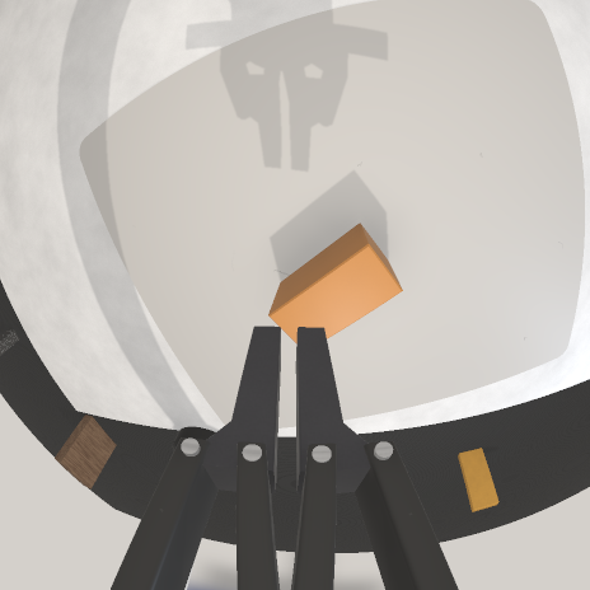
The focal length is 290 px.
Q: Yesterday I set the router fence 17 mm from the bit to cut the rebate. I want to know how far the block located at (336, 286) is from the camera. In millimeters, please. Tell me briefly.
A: The block located at (336, 286) sits about 148 mm away.
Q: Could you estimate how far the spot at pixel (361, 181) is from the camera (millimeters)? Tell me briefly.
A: Maybe 163 mm.
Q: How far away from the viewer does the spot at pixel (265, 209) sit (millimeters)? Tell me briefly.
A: 179 mm, roughly.
